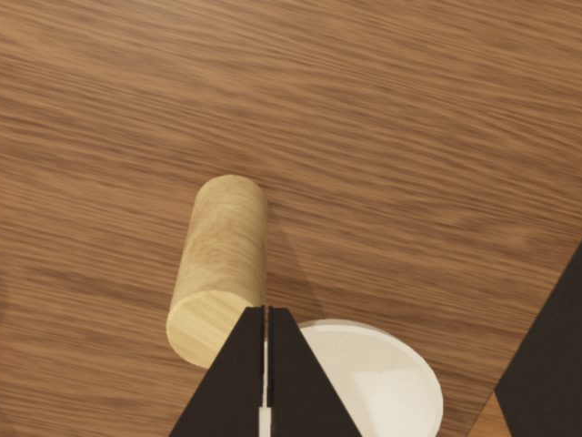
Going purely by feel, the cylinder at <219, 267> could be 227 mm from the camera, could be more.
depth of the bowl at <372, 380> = 329 mm
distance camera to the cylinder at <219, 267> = 219 mm
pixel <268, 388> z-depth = 145 mm
